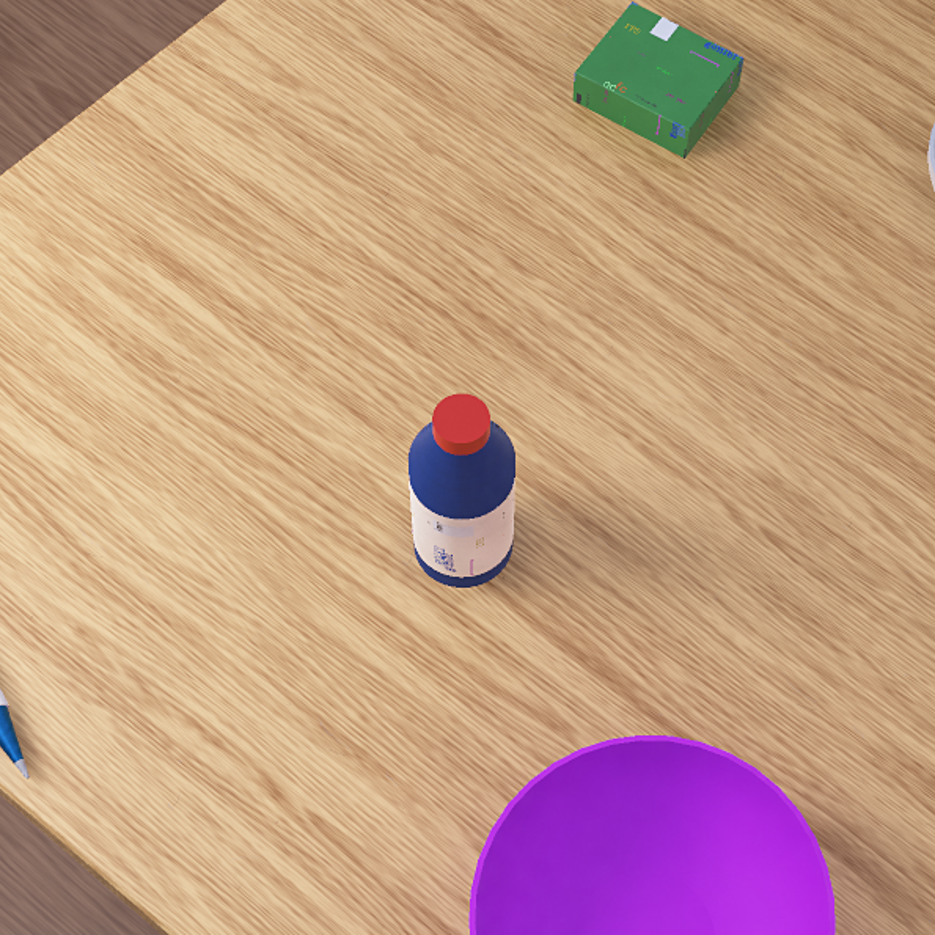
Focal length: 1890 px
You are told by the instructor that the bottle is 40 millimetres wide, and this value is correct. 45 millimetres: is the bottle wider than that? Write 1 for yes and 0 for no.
0
